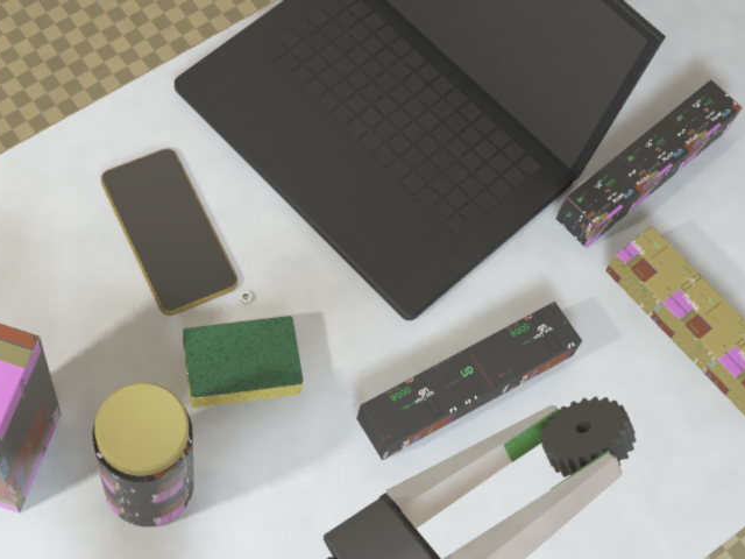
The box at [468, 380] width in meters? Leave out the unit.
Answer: 0.048
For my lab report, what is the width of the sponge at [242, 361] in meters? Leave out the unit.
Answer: 0.094
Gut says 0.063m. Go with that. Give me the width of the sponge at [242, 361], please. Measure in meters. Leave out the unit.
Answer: 0.094
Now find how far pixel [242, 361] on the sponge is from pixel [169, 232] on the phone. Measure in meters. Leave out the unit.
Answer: 0.15
